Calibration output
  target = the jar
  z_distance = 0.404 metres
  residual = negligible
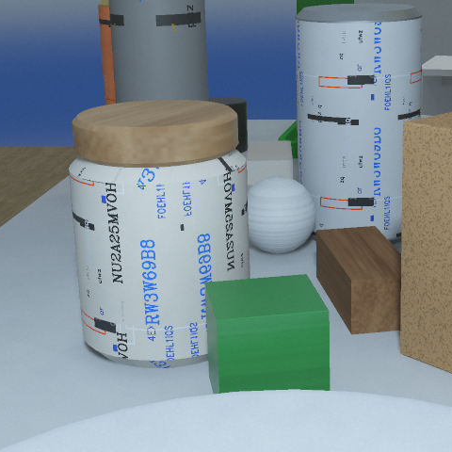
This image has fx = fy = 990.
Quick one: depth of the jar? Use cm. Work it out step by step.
Distance from the camera = 40.4 cm (as stated)
So the depth is 40.4 cm.
